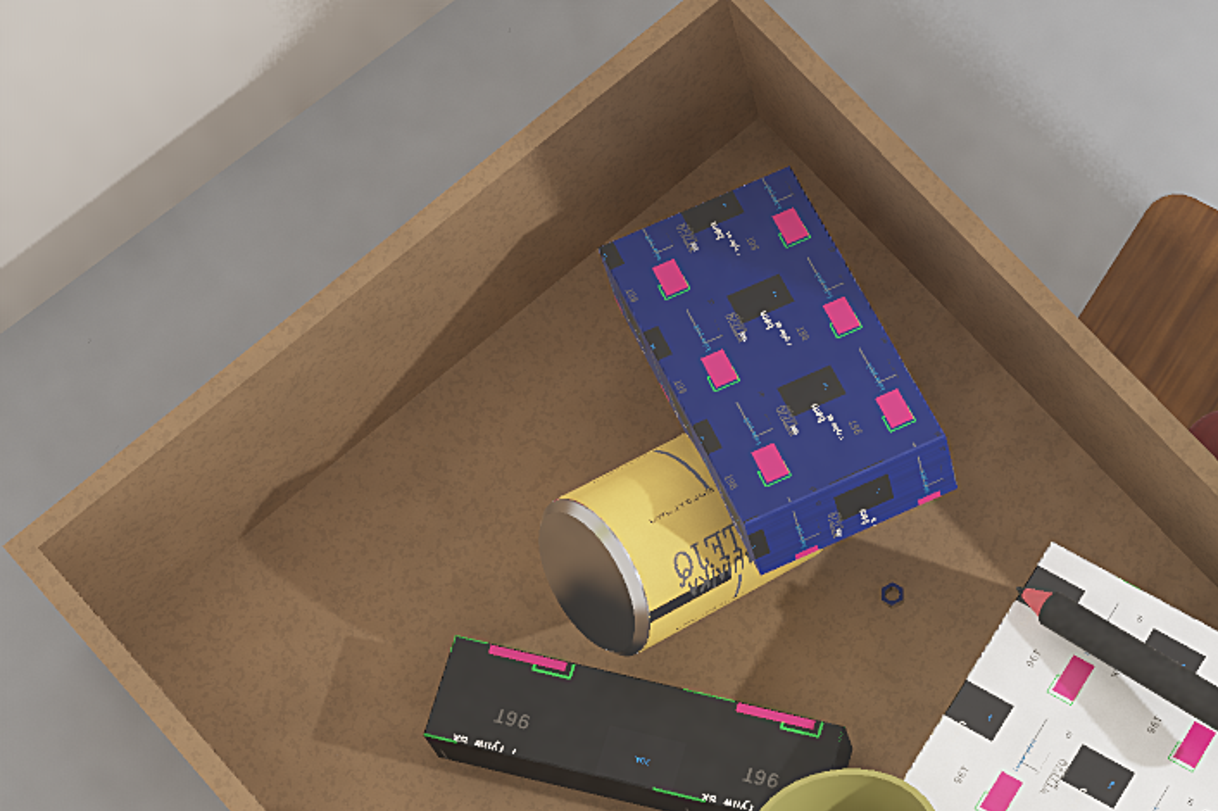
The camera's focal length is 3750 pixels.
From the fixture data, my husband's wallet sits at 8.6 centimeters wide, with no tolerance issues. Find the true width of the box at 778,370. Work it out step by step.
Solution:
Depth ≈ 159.6 cm
Edge pixels: (678, 420), (875, 316)
Apparent size = √((875 − 678)² + (420 − 316)²) = 223 px
Actual size = depth × apparent size ÷ focal length = 159.6 × 223 ÷ 3750 = 9.5 cm
